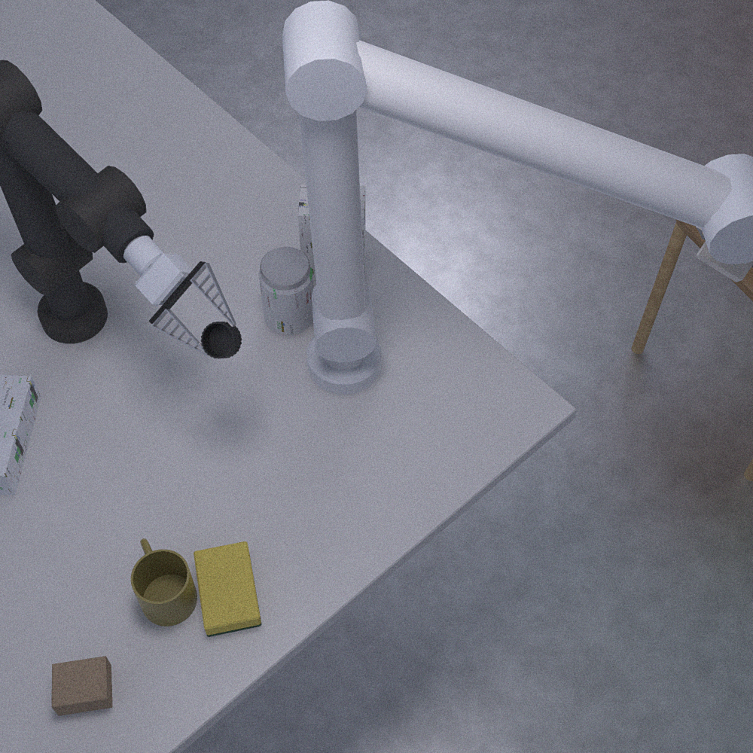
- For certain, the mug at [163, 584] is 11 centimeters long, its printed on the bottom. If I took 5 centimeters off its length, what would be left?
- That comes to 6 centimeters.
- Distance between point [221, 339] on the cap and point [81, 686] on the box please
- It comes to 46 centimeters.
